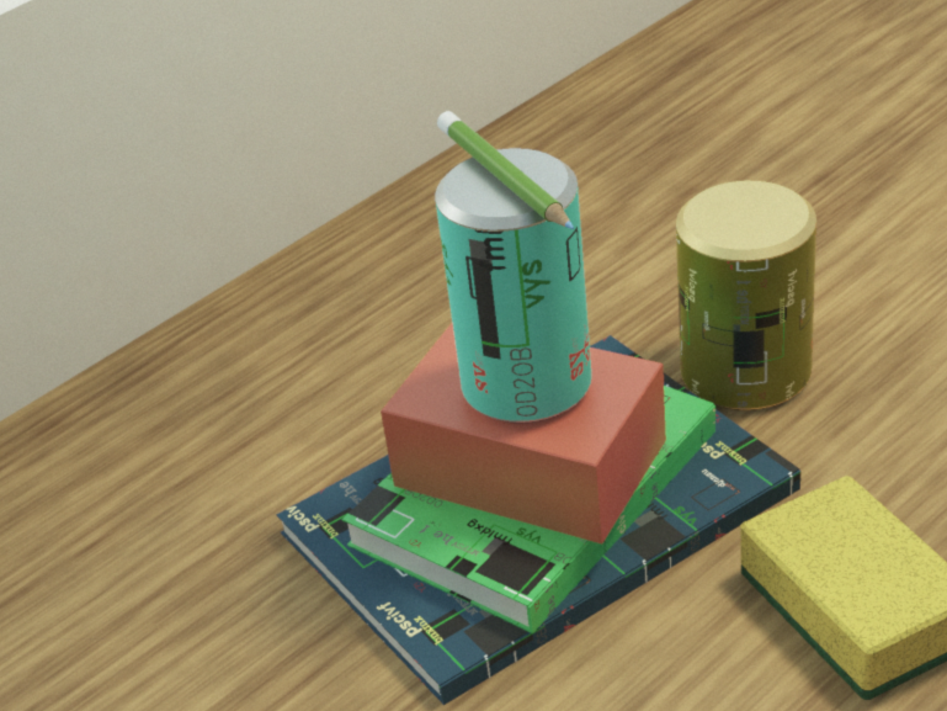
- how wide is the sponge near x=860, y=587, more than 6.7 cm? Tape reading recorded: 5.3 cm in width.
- No.
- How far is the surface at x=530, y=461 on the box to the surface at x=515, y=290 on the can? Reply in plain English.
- It comes to 6.8 cm.
